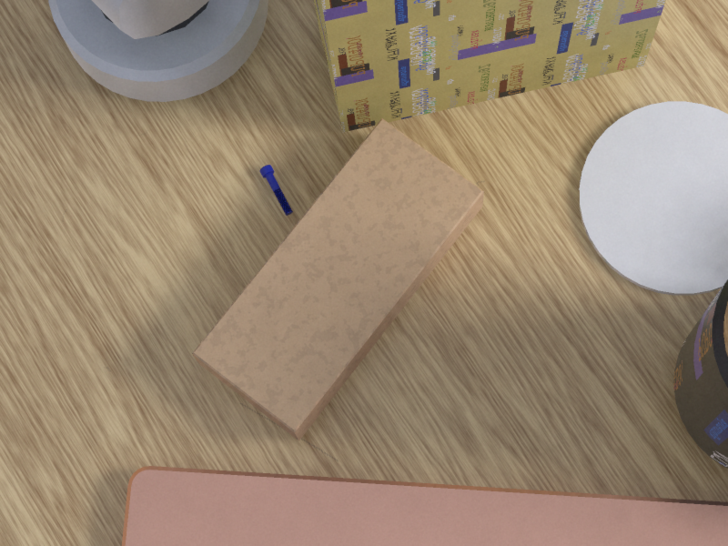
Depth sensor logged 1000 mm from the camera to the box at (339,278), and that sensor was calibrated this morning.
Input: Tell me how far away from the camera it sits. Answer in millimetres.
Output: 1000 mm.
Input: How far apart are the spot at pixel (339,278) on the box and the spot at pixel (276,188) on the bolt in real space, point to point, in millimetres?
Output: 84 mm.
